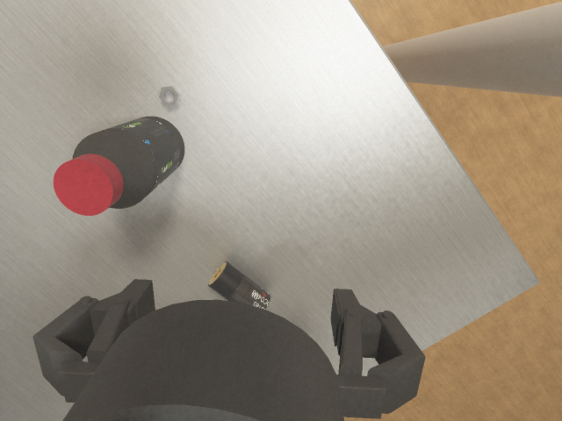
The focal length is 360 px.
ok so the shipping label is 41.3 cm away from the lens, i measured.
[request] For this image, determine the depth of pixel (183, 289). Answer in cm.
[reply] 33.2
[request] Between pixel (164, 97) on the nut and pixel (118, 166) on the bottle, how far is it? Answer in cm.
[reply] 9.3
